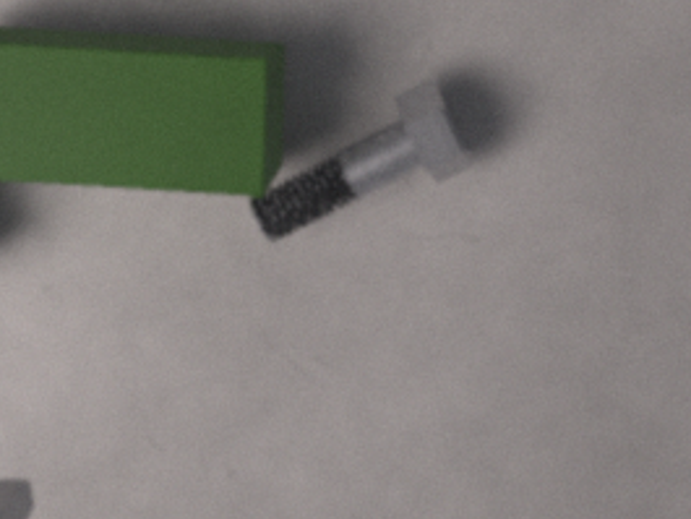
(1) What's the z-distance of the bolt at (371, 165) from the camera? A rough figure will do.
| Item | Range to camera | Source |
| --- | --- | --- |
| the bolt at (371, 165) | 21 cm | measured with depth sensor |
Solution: 21 cm
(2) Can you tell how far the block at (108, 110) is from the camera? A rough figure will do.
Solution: 20 cm
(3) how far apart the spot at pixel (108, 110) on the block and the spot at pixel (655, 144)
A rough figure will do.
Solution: 10 cm
